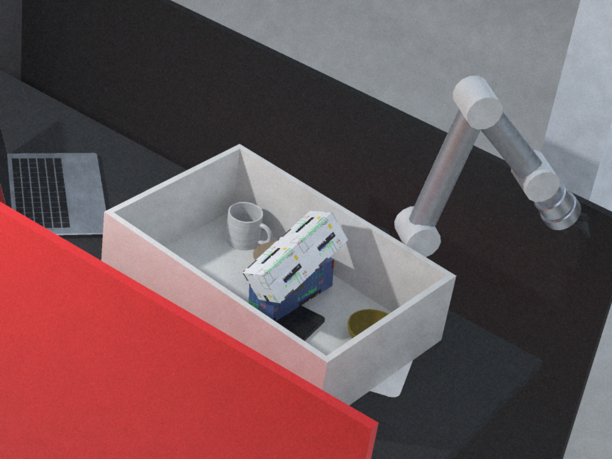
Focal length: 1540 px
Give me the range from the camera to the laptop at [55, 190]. 3.42 m
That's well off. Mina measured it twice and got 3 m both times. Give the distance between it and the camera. 3 m
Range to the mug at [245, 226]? 2.9 m
